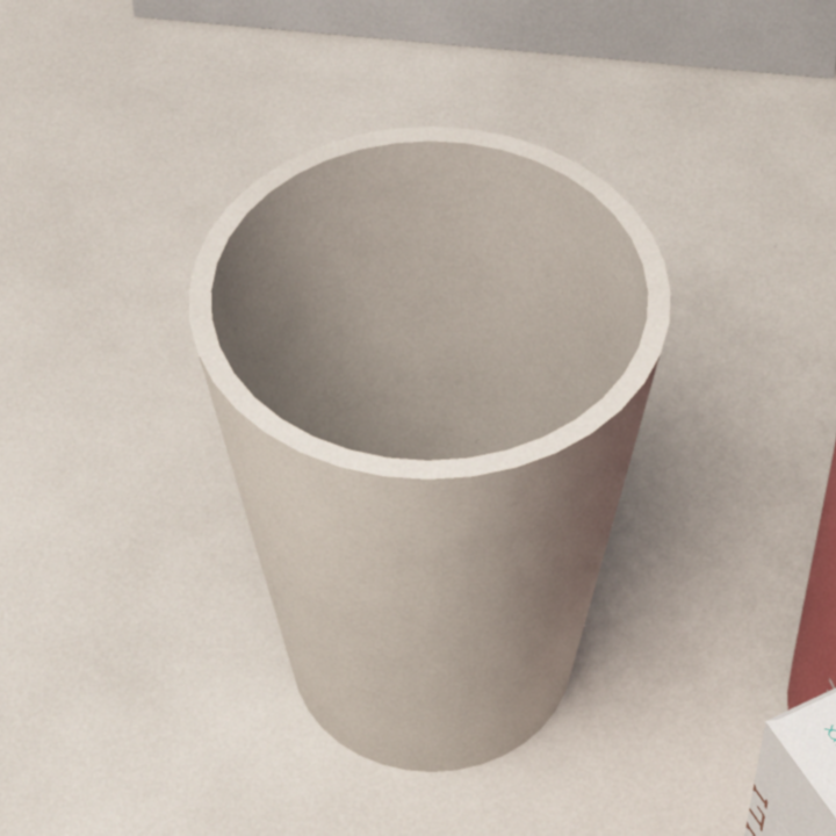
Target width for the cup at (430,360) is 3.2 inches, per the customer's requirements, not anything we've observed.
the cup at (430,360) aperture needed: 2.4 inches.
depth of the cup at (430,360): 14.6 inches.
